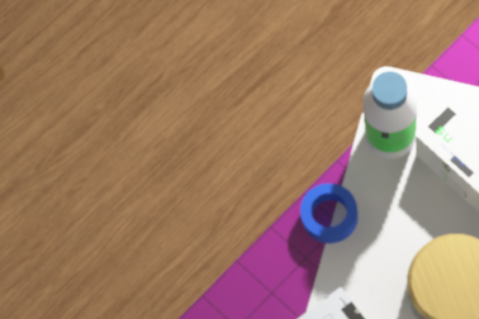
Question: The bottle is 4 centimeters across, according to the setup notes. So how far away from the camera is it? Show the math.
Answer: Physical size = 4.0 cm (as stated)
Edge pixels: (364, 114), (416, 114)
Size in the image = 416 - 364 = 52 px
Focal length ≈ 1080 px
Distance from the camera = focal length · physical size / size in the image = 1080 · 4.0 / 52 = 83.1 cm
